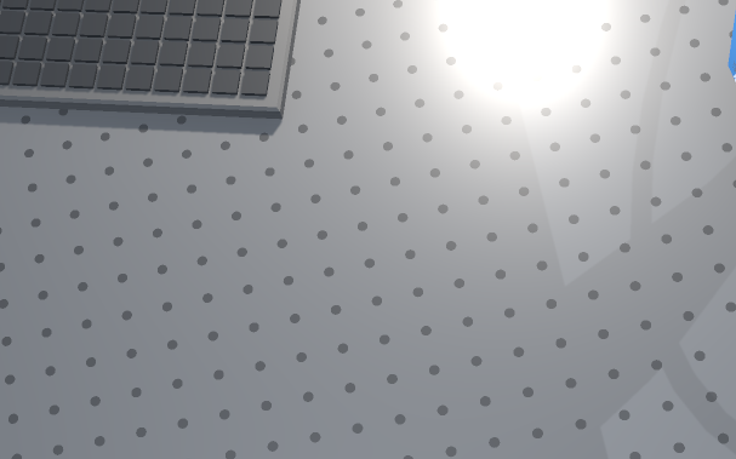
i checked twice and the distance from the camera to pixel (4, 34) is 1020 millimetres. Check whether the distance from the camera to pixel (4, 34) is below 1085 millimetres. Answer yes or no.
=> yes
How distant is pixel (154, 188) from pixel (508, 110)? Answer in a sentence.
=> The segment joining pixel (508, 110) and pixel (154, 188) has a length of 214 millimetres.
